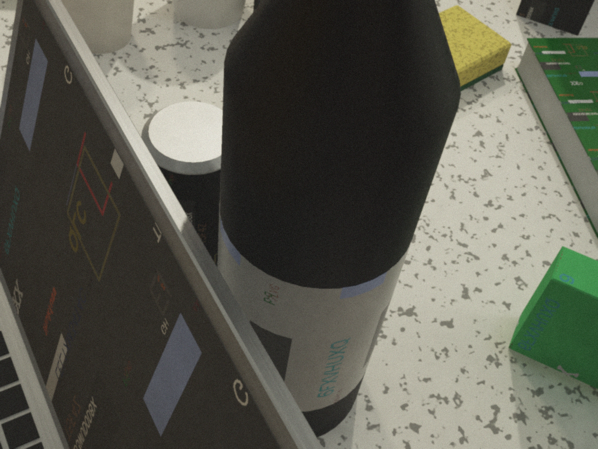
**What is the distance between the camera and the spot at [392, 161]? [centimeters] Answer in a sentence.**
I'd estimate 25.7 cm.

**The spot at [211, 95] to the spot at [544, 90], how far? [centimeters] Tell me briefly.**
Looks like 27.4 cm.

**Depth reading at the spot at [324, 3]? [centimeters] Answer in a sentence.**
It's about 23.5 cm away.

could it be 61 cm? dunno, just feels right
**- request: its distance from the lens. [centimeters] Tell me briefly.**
Looks like 23.5 cm.

